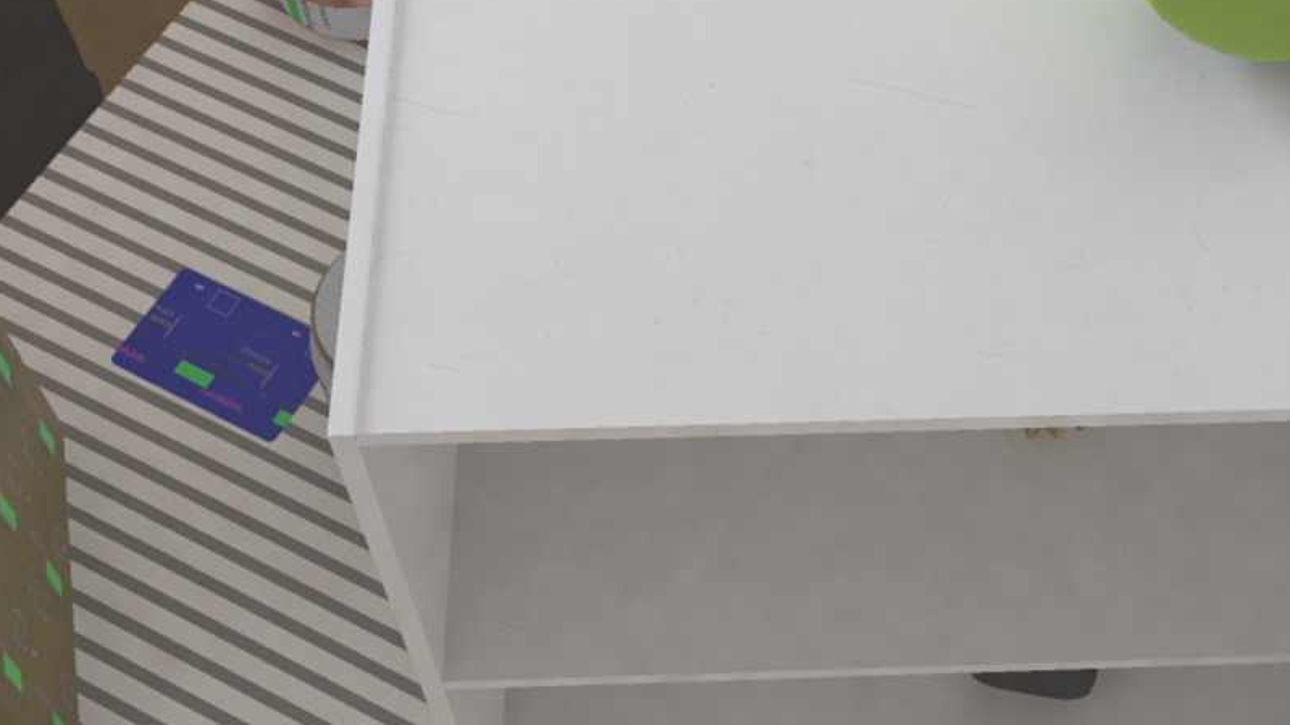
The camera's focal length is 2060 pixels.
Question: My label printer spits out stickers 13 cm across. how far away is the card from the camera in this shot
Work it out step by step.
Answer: True size: about 5.3 cm
Opposite edges: (196, 406), (249, 299)
Size in the image = sqrt((249 - 196)^2 + (406 - 299)^2) = 119 px
Distance = focal length * true size / size in the image = 2060 * 5.3 / 119 = 91.7 cm
